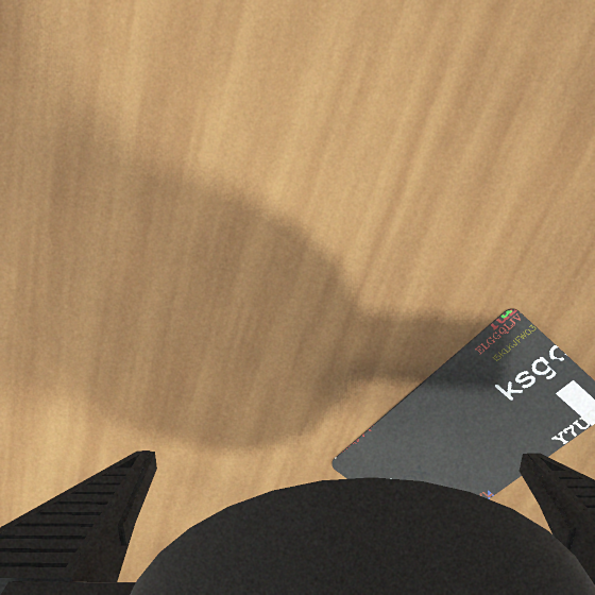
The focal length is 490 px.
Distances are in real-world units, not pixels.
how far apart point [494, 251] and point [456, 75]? Approx. 51 mm
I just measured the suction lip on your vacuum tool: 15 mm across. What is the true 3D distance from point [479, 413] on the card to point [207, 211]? Approx. 113 mm
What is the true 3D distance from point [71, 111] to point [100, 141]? Approx. 11 mm
